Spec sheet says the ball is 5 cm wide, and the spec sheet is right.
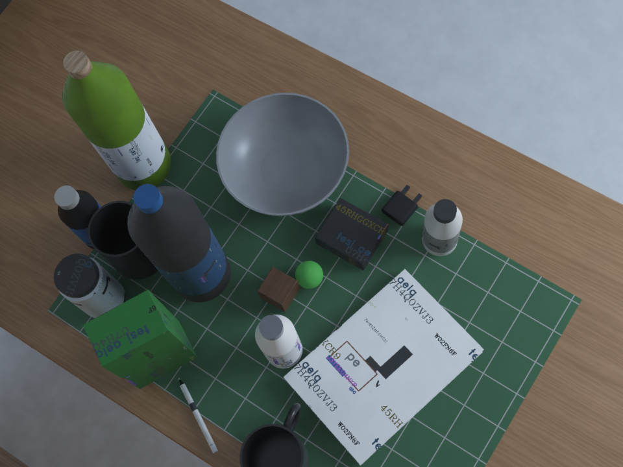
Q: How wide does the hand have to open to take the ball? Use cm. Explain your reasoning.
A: Physical span = 5.0 cm, as given
No estimate is needed, so the answer is 5.0 cm.
